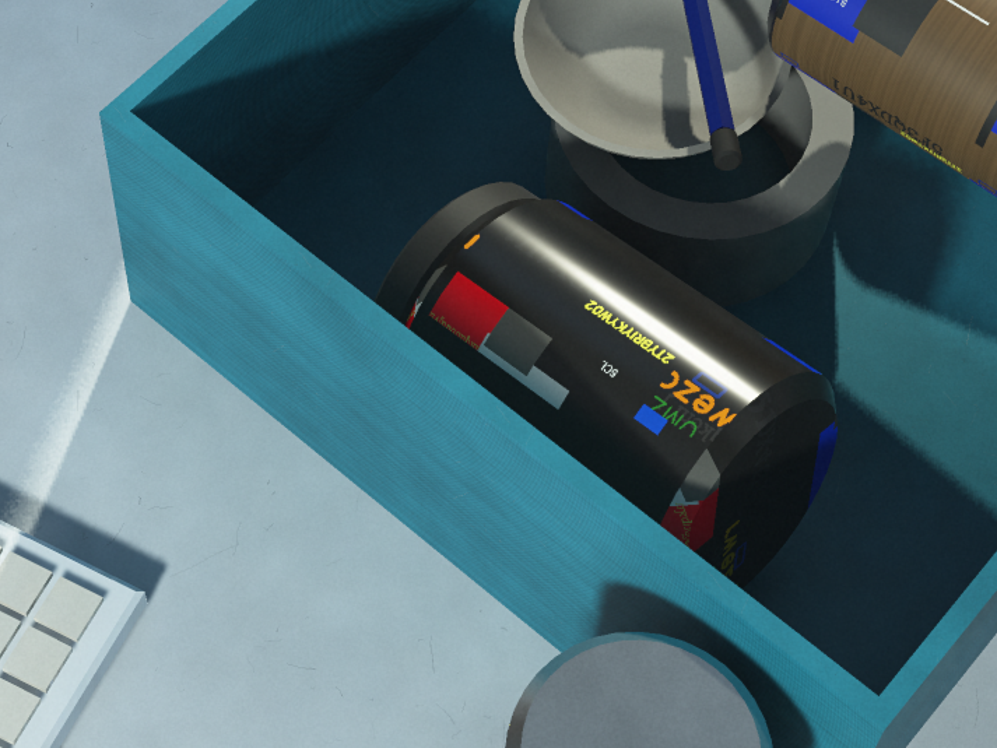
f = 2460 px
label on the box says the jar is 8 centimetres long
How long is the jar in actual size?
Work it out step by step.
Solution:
Real size: about 8.0 cm, as given
No estimate is needed, so the answer is 8.0 cm.
